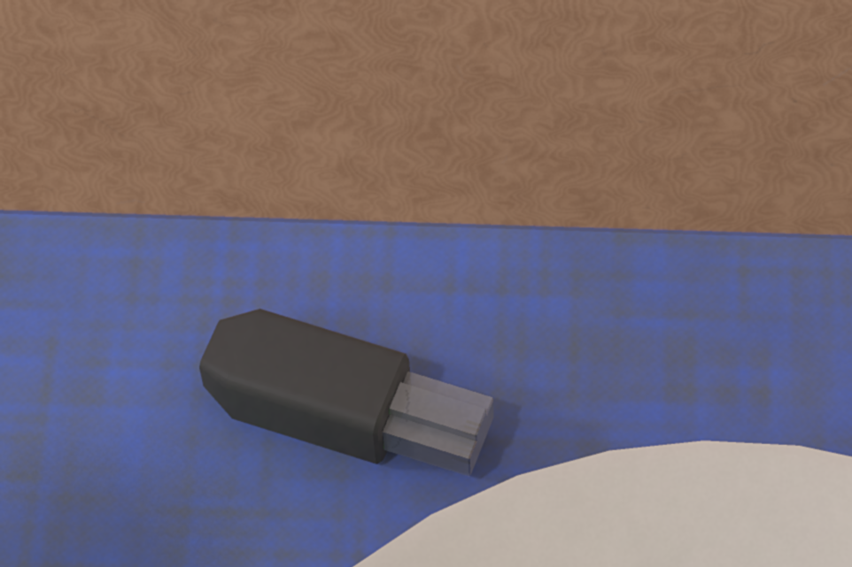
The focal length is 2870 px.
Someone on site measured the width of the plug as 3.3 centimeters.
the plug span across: 3.3 centimeters
